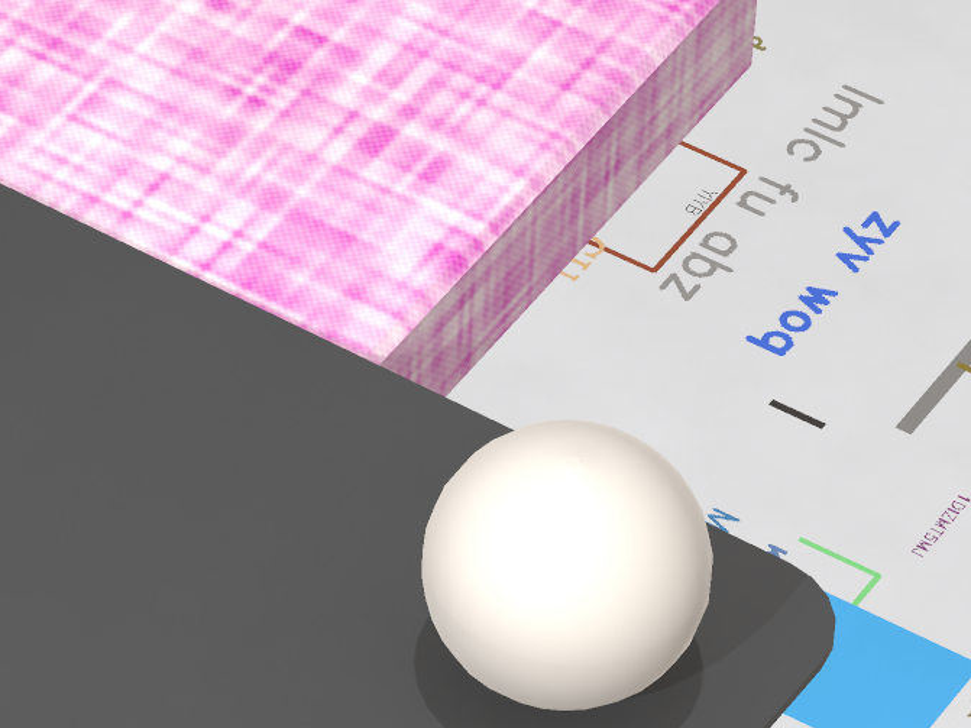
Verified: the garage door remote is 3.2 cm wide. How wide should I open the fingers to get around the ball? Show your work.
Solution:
Depth: about 108.6 cm
Edges: (436, 506), (698, 623)
Span in pixels = sqrt((698 - 436)^2 + (623 - 506)^2) = 287 px
Focal length: about 7430 px
Real span = depth * span in pixels / focal length = 108.6 * 287 / 7430 = 4.2 cm
